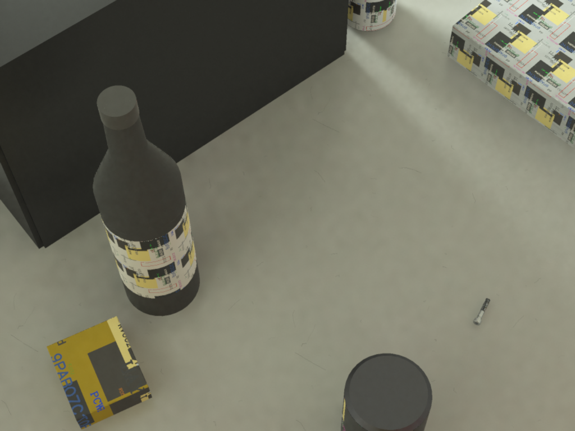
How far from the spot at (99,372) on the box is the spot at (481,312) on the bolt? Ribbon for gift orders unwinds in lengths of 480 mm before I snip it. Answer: roughly 374 mm
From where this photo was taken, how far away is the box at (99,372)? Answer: Its depth is about 971 mm.
